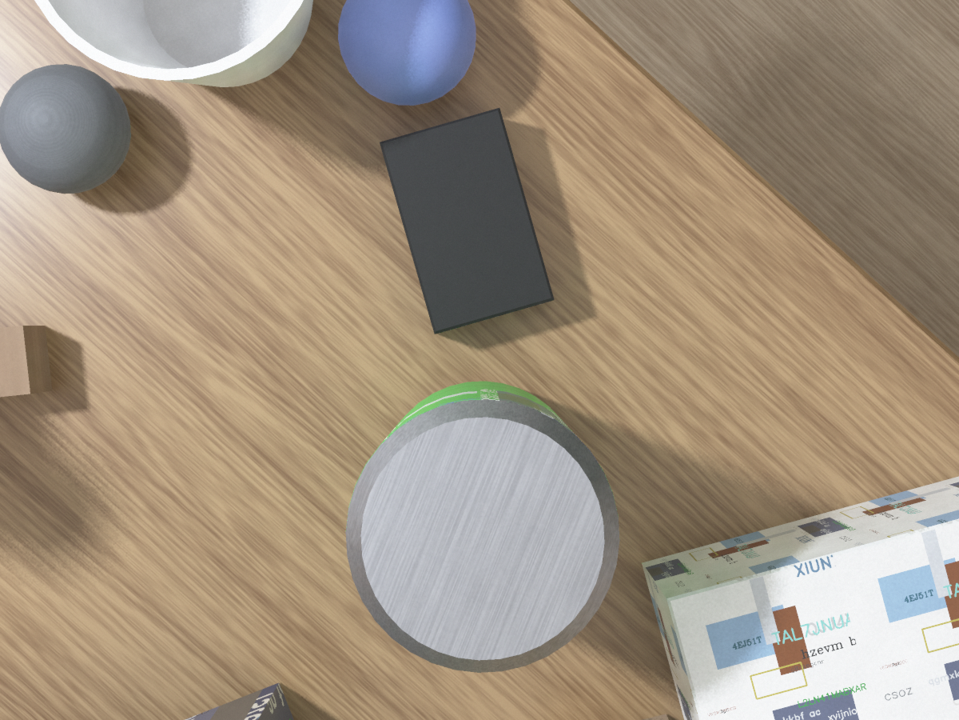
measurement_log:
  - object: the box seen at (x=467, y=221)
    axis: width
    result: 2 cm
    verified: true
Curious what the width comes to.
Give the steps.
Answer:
Actual size = 2.0 cm (your figure)
Answer: 2.0 cm
